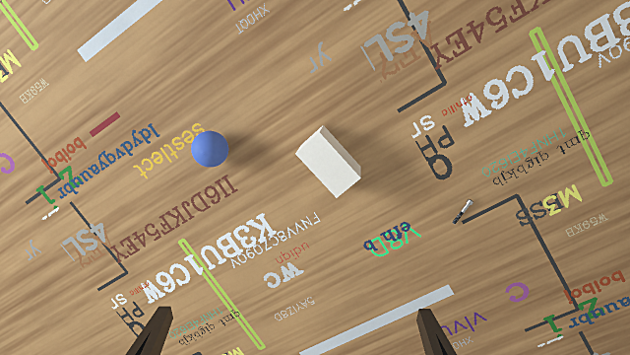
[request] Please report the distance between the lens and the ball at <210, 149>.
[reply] 27.2 cm
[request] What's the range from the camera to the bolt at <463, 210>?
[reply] 28.7 cm
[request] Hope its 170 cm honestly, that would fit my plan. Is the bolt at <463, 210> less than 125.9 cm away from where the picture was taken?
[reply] yes
